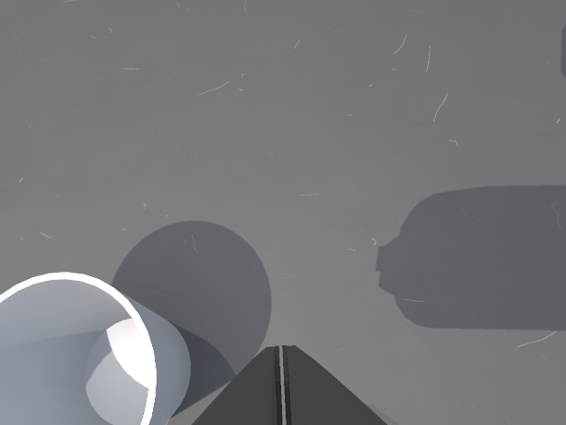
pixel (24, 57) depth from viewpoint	323 millimetres.
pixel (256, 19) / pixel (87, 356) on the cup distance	236 millimetres.
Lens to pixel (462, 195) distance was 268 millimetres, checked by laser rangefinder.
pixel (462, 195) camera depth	268 millimetres.
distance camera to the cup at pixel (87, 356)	271 millimetres.
